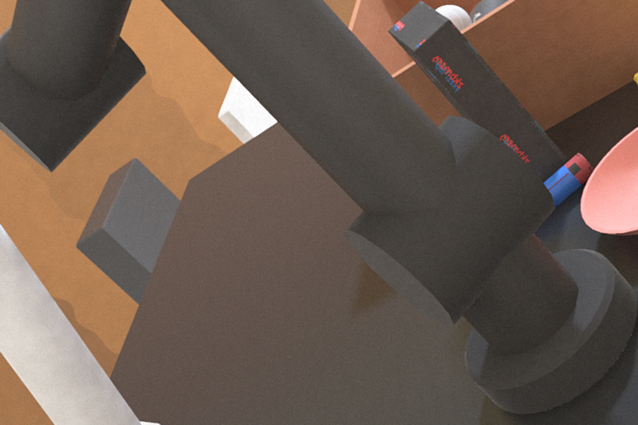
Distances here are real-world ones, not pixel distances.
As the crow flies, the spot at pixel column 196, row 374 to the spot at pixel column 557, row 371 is 53 centimetres.
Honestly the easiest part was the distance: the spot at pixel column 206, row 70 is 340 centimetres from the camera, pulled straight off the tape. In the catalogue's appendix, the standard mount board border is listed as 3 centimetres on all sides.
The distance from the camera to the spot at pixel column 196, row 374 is 124 centimetres.
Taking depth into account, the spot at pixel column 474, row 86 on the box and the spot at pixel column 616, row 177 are 12 centimetres apart.
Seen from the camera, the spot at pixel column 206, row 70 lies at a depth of 340 centimetres.
